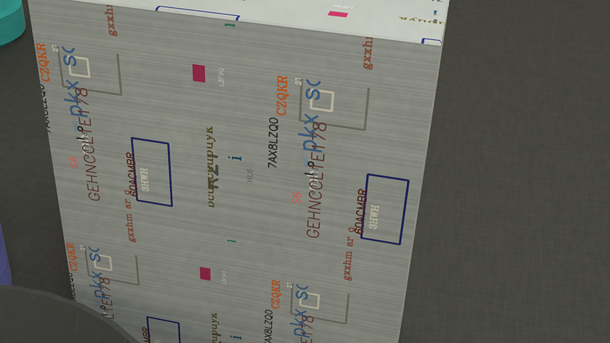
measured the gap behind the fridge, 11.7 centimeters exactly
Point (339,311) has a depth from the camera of 37 centimeters.
